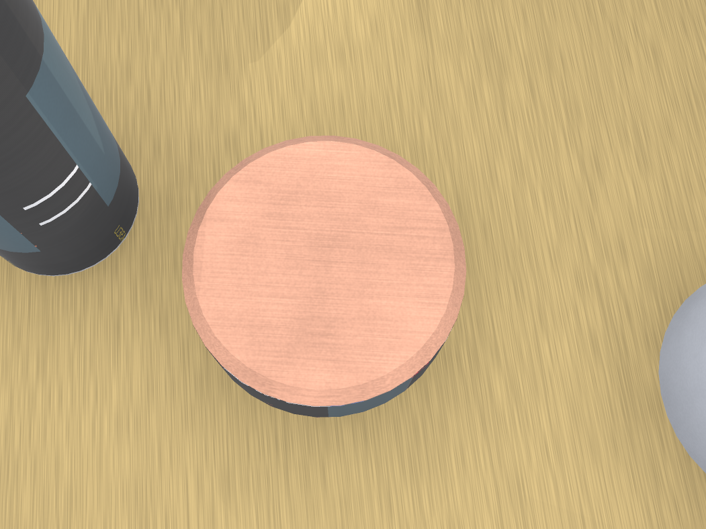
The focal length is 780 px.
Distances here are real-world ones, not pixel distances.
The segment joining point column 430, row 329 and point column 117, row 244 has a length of 110 millimetres.
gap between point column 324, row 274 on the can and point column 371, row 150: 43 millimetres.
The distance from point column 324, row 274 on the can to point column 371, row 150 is 43 millimetres.
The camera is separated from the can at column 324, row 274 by 229 millimetres.
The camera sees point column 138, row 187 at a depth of 269 millimetres.
